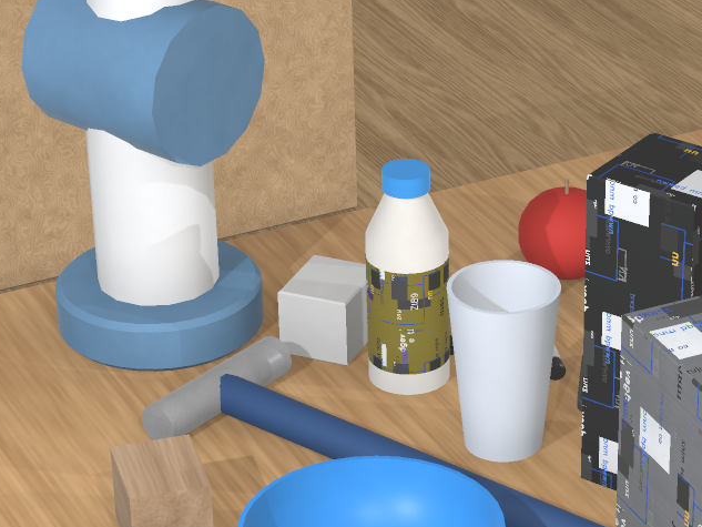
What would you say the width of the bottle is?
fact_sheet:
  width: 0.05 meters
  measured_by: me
You said it's 0.05 meters.

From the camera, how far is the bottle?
Depth: 1.66 meters.

